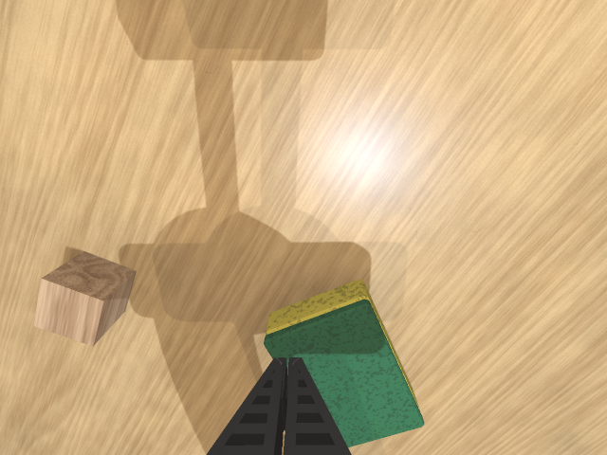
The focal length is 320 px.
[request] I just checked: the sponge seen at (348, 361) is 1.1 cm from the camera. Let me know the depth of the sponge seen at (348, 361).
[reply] 1.1 cm can't be right. It looks like about 17 cm.
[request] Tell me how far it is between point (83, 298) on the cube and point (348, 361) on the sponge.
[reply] 13 cm.
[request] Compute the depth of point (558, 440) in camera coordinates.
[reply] 22 cm.
